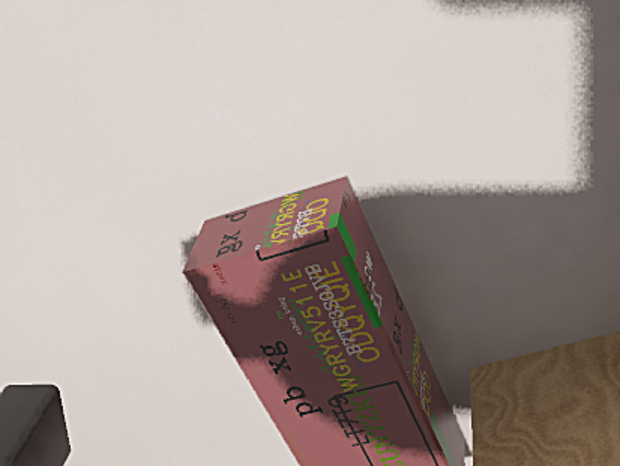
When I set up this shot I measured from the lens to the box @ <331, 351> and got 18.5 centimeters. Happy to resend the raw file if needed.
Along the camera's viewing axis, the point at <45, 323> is 22 centimeters out.
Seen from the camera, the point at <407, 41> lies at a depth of 16.9 centimeters.
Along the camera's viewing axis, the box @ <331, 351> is 18.5 centimeters out.
